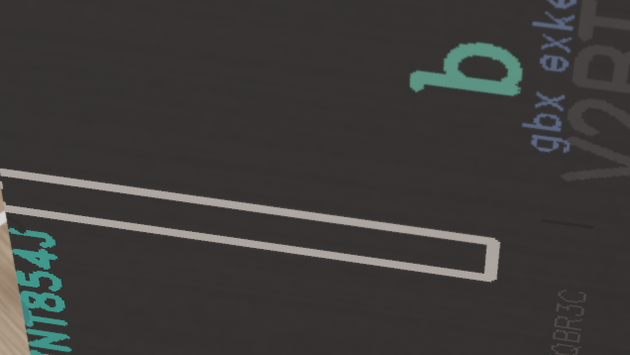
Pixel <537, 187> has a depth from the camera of 0.314 metres.
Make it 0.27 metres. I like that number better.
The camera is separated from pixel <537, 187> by 0.314 metres.
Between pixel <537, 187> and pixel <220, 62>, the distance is 0.045 metres.
